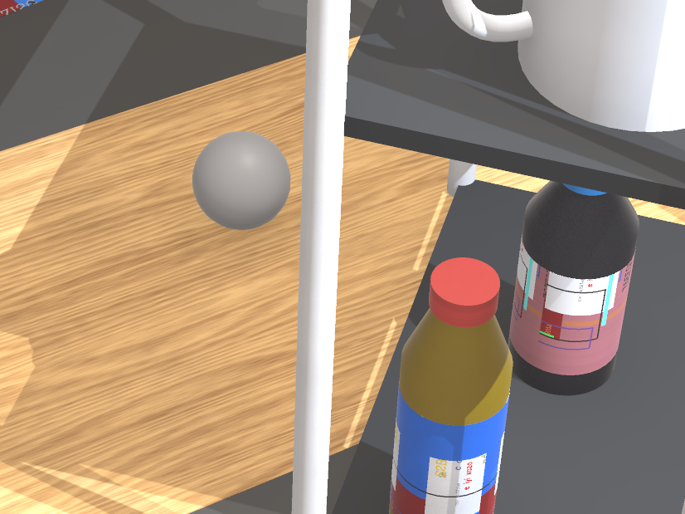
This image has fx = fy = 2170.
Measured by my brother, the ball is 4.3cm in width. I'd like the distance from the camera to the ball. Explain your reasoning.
Actual size = 4.3 cm, as given
Opposite edges: (192, 180), (289, 180)
Size in the image = 289 − 192 = 97 px
Depth = focal length × actual size ÷ size in the image = 2170 × 4.3 ÷ 97 = 96.2 cm
